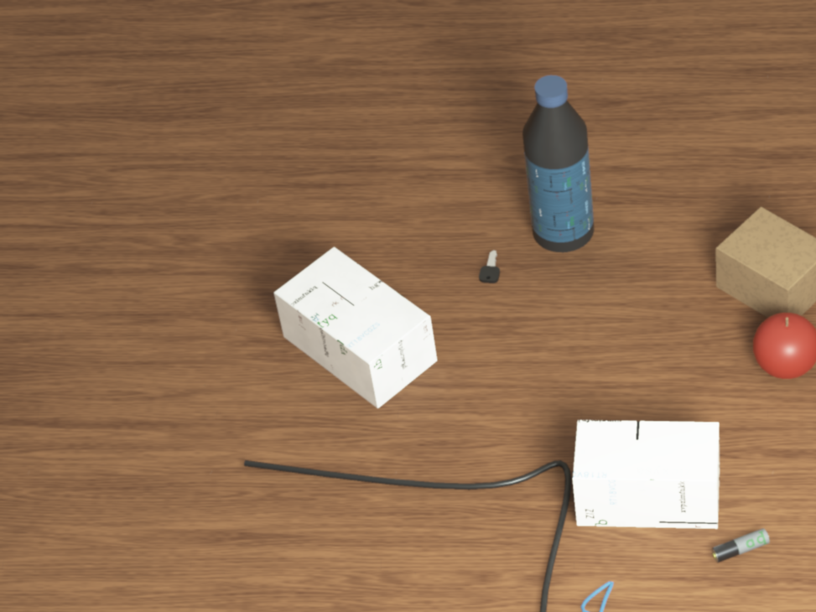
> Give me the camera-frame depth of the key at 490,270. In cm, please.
238 cm.
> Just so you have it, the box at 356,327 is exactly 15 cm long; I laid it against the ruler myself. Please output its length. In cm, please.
15 cm.
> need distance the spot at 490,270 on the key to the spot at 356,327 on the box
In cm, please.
18 cm.
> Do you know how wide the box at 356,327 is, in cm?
10 cm.
